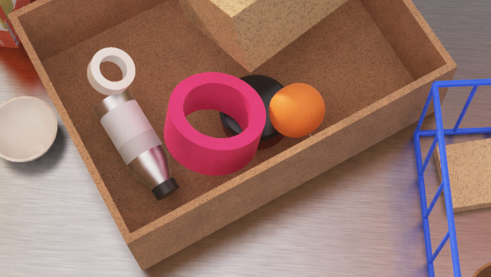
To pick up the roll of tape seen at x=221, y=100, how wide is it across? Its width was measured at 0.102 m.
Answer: The stated value is 0.102 m.
